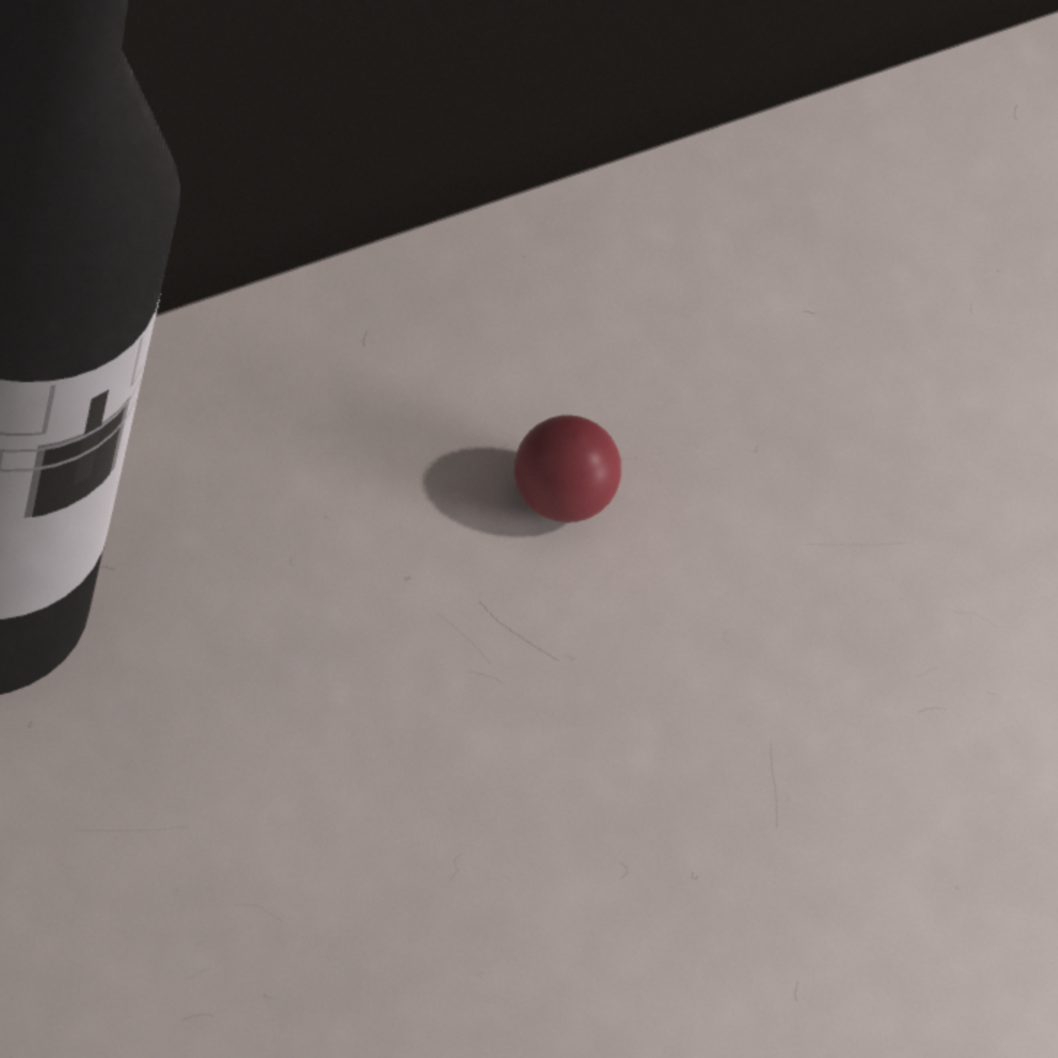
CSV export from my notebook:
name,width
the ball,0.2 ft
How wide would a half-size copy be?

0.1 ft

